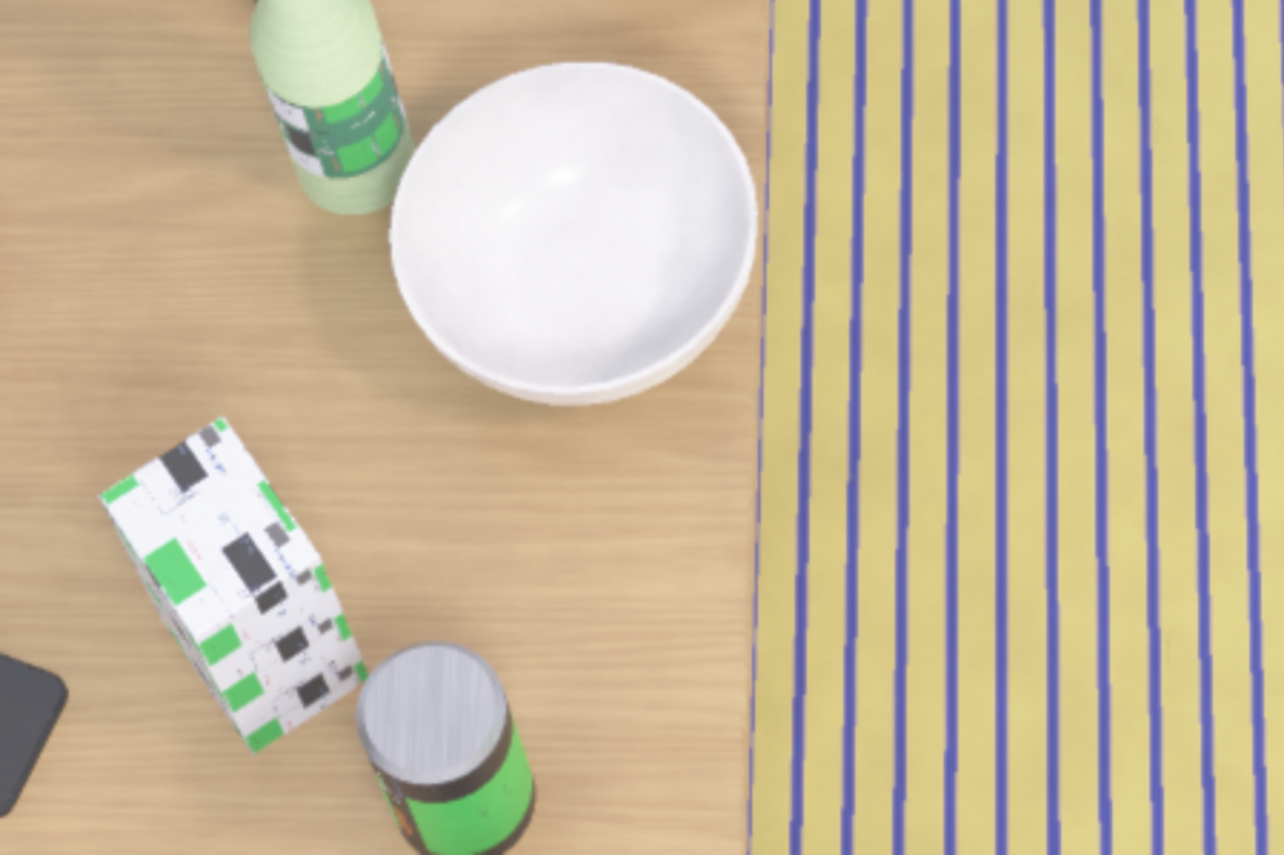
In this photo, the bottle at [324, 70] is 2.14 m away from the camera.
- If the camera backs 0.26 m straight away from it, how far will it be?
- 2.4 m
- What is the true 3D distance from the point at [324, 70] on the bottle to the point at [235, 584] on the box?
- 0.26 m
